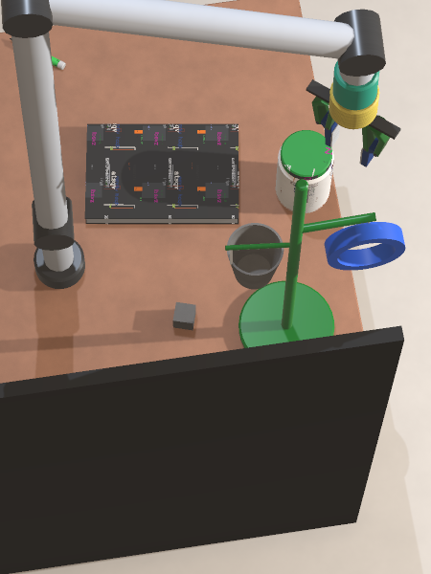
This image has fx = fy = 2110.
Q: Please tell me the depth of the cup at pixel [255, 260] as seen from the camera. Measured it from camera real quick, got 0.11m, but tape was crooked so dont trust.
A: 2.87m
